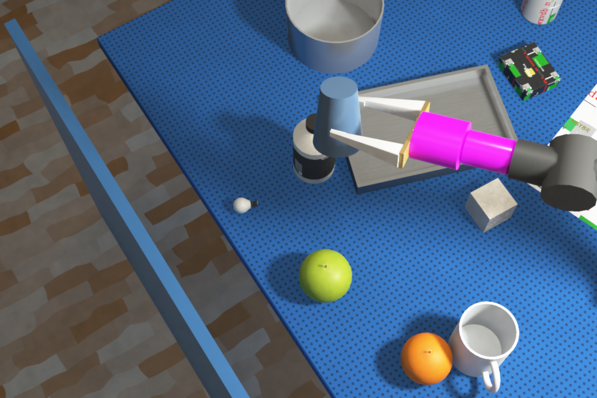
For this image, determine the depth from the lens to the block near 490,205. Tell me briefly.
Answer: It's about 135.1 cm away.
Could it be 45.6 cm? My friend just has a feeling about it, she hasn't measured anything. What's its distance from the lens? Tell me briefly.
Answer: It's roughly 135.1 cm from the lens.
